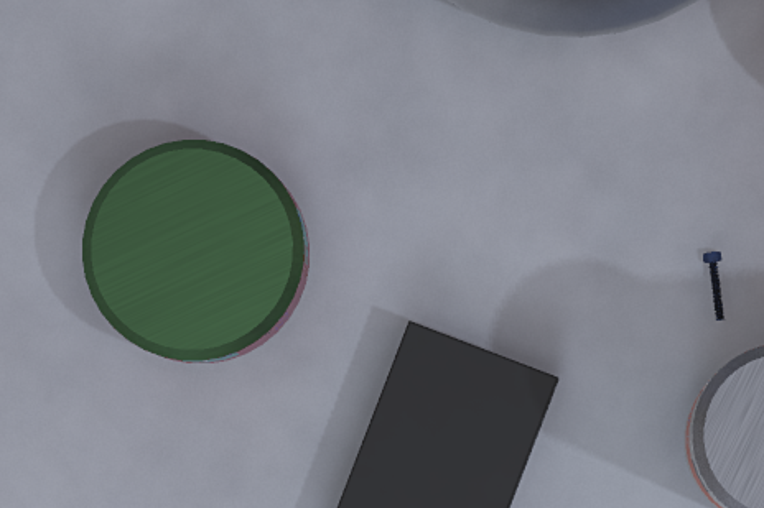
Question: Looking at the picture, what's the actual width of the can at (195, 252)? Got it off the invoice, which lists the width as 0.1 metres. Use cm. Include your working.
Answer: Actual size ≈ 10.0 cm (your figure)
Answer: 10.0 cm
